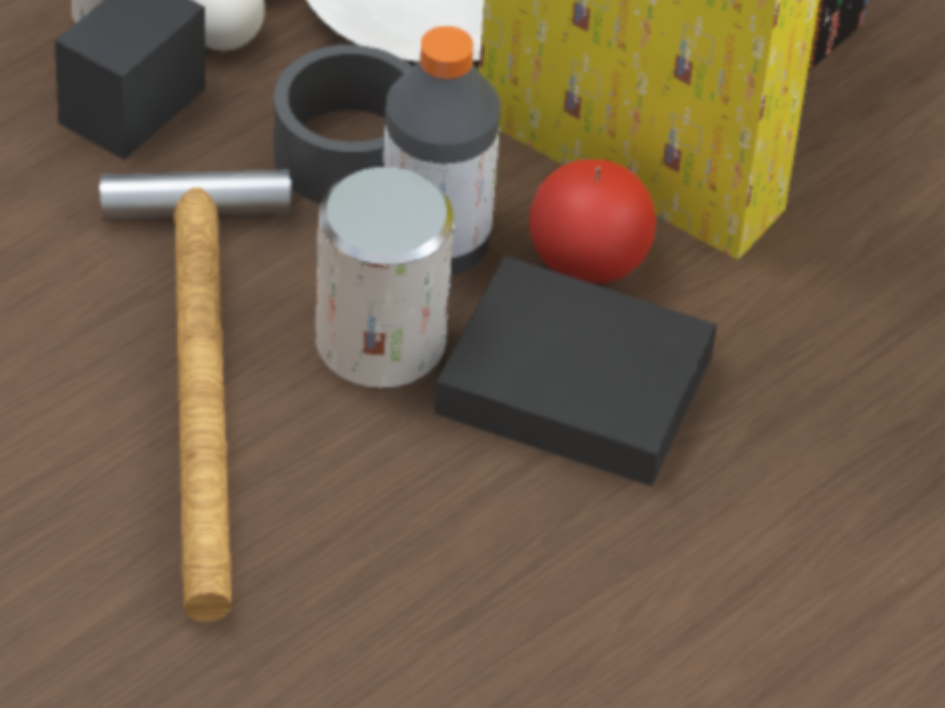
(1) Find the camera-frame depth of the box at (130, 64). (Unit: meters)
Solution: 1.9
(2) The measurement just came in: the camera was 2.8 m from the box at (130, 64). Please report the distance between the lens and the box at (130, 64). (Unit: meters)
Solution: 2.8
